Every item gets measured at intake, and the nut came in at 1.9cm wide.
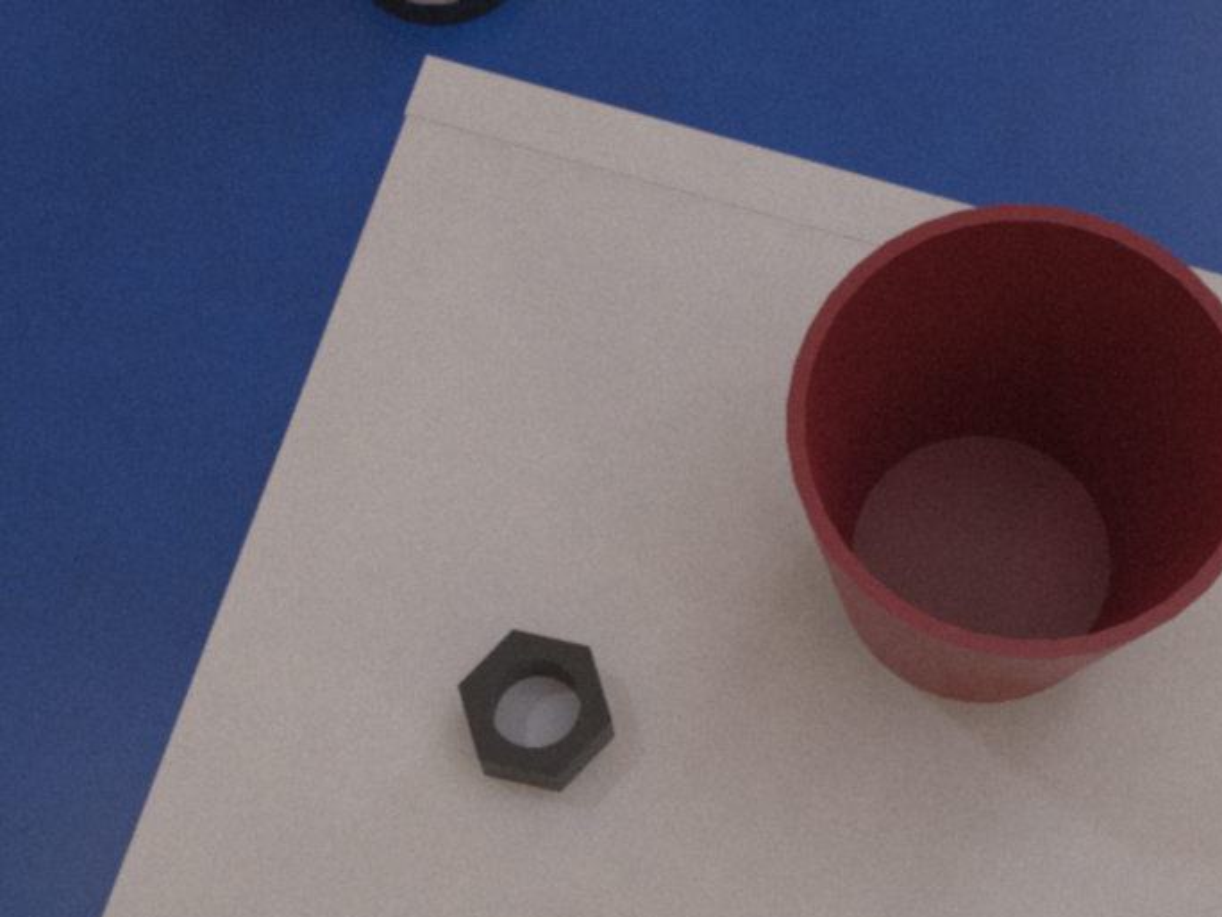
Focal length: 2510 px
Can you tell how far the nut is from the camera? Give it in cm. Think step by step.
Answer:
Physical size ≈ 1.9 cm, as given
Edges: (471, 729), (602, 692)
Apparent size = √((602 - 471)² + (729 - 692)²) = 136 px
Distance = focal length · physical size / apparent size = 2510 · 1.9 / 136 = 35.1 cm
